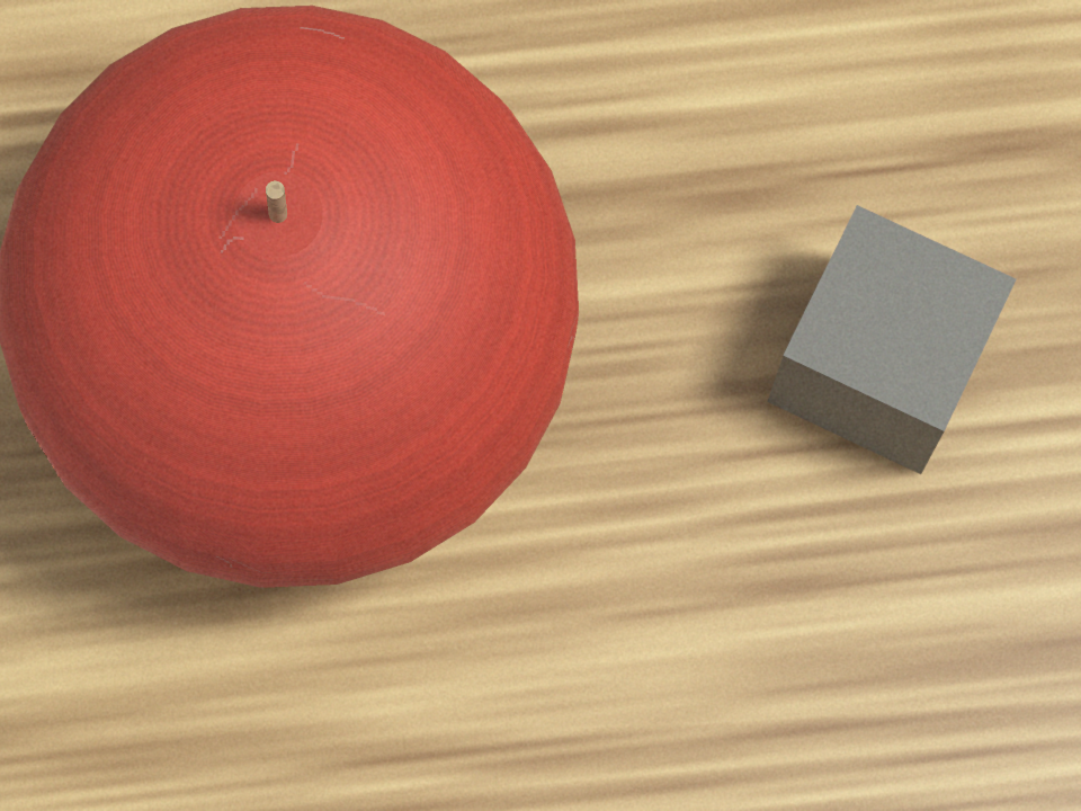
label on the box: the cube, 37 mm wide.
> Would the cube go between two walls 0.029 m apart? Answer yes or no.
no
